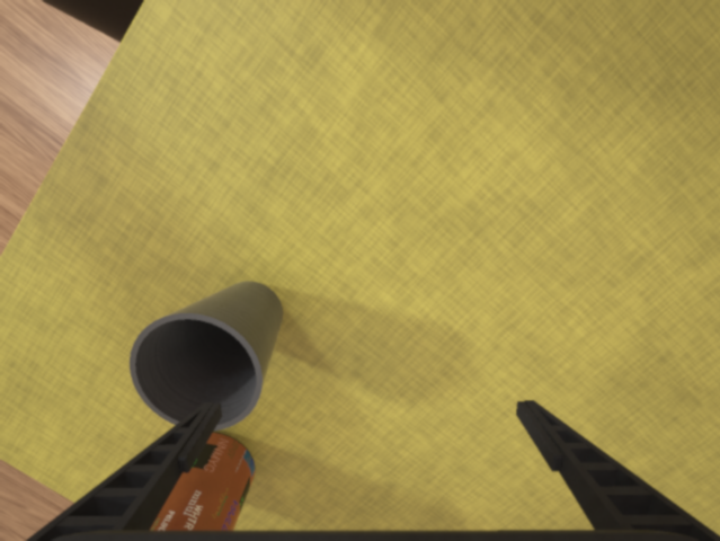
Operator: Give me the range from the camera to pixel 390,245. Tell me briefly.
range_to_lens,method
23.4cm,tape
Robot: That's 23.4cm.
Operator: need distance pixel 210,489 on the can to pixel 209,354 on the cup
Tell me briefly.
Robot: It comes to 9.3cm.
